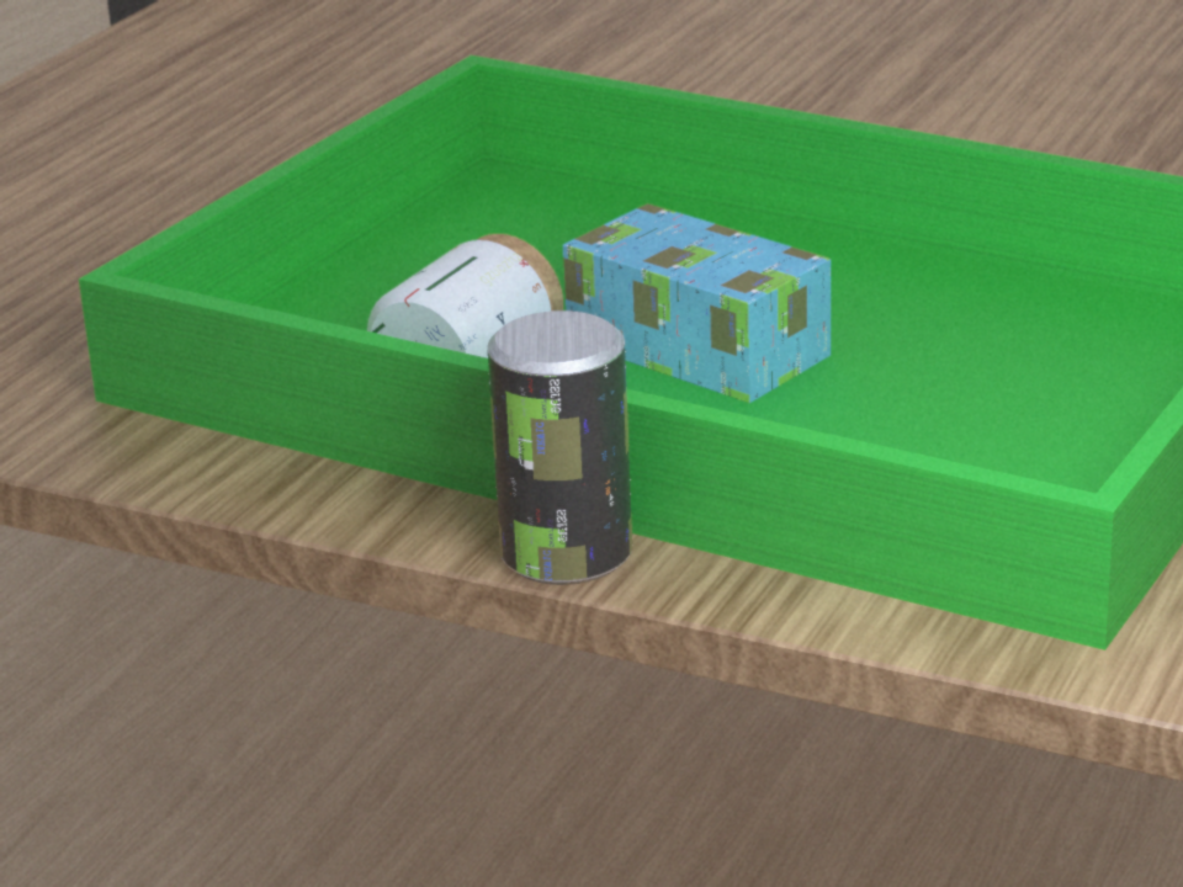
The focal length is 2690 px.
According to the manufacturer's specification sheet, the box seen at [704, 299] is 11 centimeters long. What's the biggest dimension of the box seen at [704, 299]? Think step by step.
Physical span = 11.0 cm (your figure)
Answer: 11.0 cm
